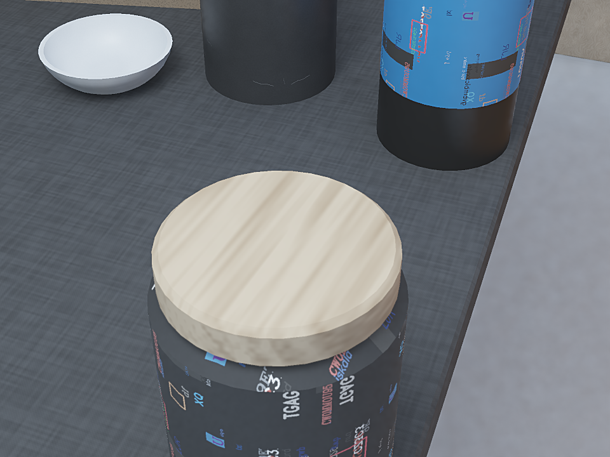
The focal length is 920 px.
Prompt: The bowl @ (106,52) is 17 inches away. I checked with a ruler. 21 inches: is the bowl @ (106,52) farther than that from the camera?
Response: no

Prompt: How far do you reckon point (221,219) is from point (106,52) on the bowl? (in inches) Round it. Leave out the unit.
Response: 10

